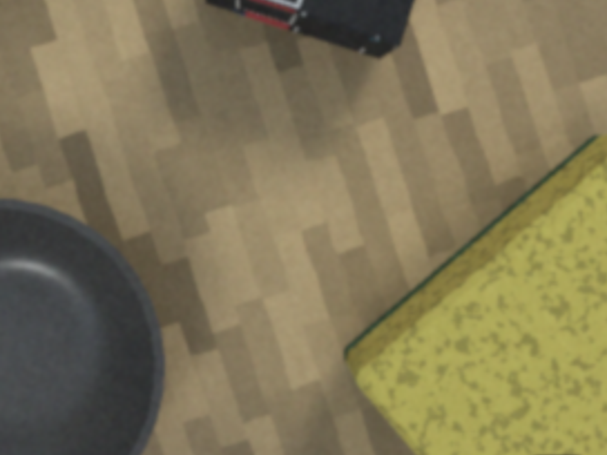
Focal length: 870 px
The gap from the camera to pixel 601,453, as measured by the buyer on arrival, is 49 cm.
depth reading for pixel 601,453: 49 cm
